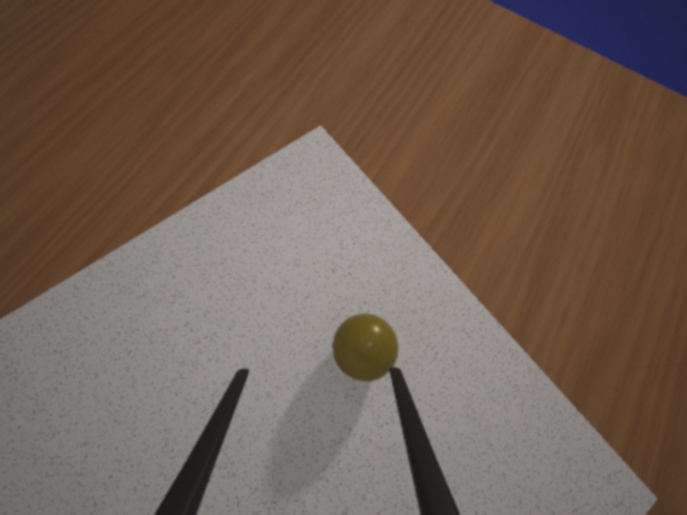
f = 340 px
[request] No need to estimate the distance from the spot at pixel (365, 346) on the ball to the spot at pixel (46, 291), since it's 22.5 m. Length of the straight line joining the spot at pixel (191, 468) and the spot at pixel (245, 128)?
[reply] roughly 25.5 centimetres
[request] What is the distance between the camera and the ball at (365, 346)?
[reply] 20 centimetres.
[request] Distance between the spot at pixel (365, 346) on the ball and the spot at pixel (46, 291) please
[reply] I think there's been a mix-up: it looks like 22.5 centimetres, not 22.5 m.
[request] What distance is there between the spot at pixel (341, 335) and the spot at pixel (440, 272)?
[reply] 10 centimetres or so.
